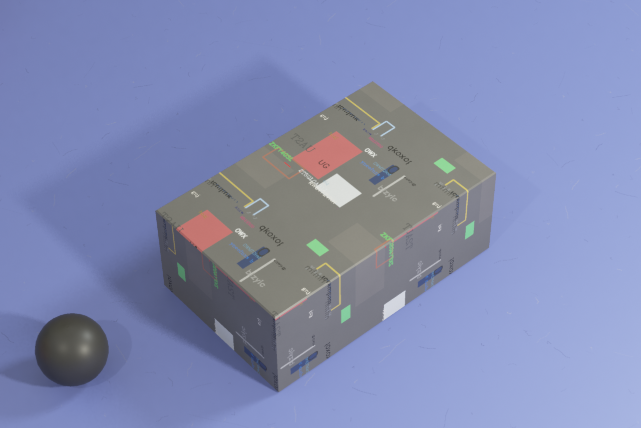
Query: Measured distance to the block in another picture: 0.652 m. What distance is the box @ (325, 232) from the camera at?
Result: 0.875 m
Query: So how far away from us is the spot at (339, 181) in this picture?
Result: 0.902 m
